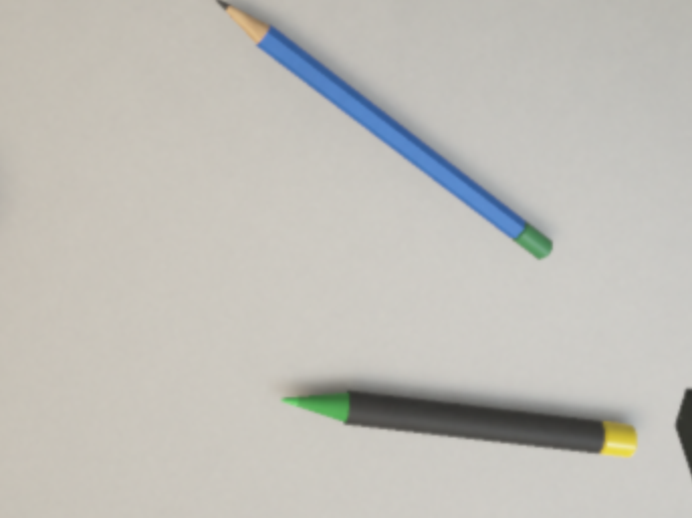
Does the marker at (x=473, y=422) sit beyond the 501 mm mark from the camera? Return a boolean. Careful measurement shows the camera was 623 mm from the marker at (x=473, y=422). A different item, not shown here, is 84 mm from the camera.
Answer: true
